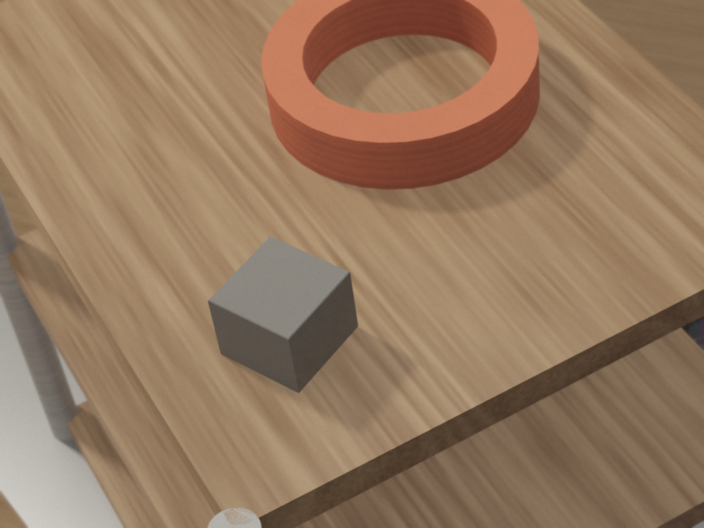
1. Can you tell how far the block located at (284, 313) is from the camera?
553 mm
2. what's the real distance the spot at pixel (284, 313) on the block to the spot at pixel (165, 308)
64 mm
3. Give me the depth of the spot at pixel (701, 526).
842 mm
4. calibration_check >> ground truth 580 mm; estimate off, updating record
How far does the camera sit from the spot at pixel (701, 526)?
580 mm
